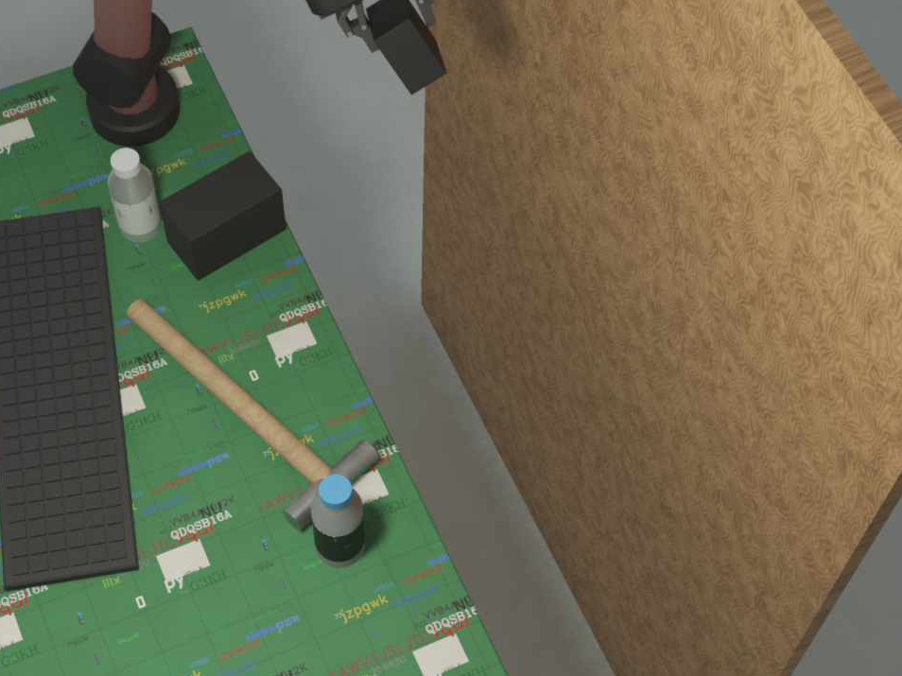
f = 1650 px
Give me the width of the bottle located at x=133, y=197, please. approximately 0.05 metres
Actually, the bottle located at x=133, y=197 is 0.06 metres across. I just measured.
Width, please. 0.06 metres
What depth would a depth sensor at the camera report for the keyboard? approximately 2.23 metres
